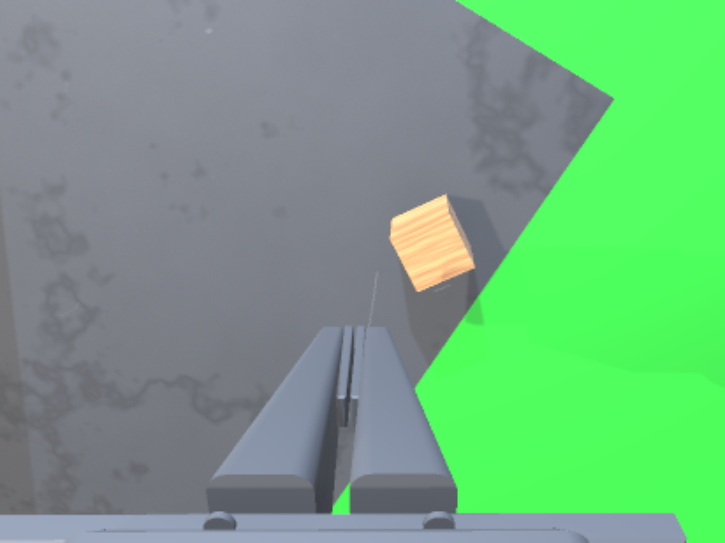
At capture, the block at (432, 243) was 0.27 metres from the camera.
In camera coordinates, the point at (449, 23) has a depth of 0.26 metres.
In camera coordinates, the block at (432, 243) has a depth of 0.27 metres.
